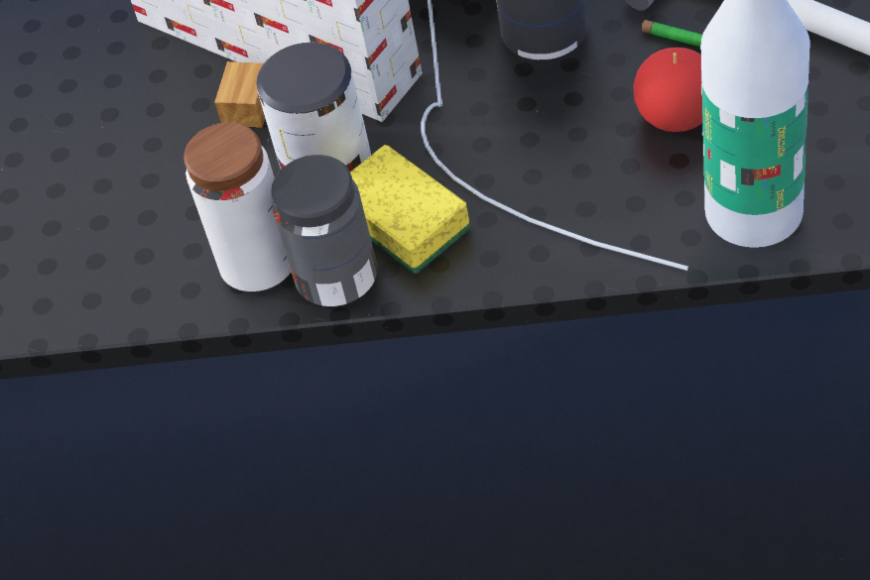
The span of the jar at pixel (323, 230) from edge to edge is 6 cm.
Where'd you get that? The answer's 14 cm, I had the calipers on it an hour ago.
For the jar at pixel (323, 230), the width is 14 cm.
